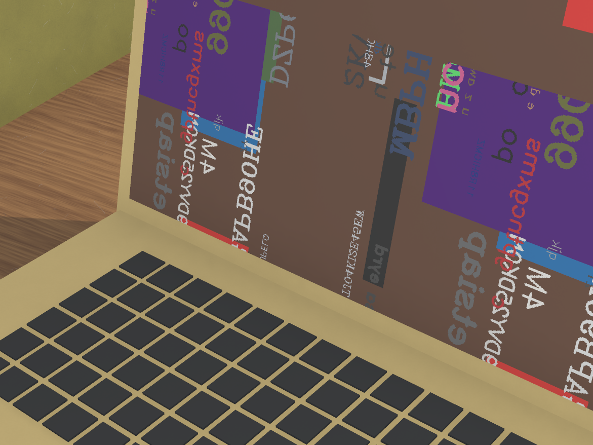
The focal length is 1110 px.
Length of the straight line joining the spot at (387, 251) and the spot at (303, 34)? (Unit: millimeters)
~102 millimeters

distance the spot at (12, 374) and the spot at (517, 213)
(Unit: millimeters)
~223 millimeters

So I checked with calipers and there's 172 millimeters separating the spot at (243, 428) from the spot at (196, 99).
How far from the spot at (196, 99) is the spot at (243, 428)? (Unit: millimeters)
172 millimeters

